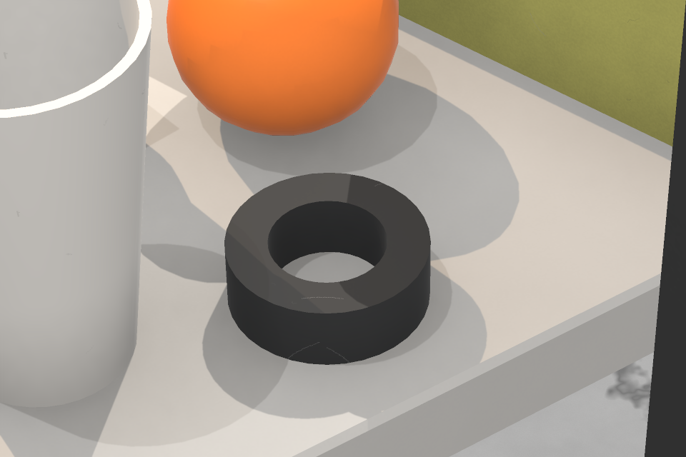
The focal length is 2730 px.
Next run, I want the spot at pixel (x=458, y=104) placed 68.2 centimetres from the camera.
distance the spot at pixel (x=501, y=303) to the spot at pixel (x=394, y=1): 9.6 centimetres
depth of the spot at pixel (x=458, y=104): 79.8 centimetres
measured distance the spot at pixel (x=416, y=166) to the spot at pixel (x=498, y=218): 3.2 centimetres
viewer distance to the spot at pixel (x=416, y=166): 77.9 centimetres
